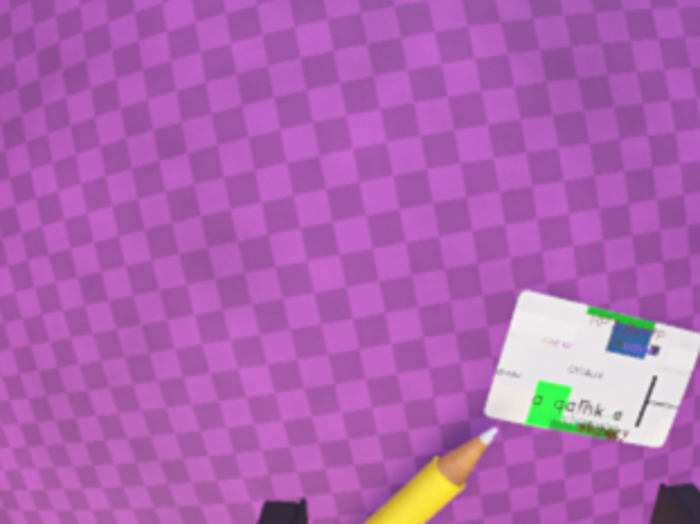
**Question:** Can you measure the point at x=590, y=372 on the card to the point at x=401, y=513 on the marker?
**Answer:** ~9.6 cm

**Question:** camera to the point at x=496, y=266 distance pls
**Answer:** 20.9 cm, roughly.

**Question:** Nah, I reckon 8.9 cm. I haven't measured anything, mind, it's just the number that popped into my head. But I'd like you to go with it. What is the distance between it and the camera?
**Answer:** That's 20.9 cm.

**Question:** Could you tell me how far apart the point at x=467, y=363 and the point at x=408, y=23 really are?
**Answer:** About 13.2 cm apart.

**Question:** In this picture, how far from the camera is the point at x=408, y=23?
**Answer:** It's 19.7 cm away.

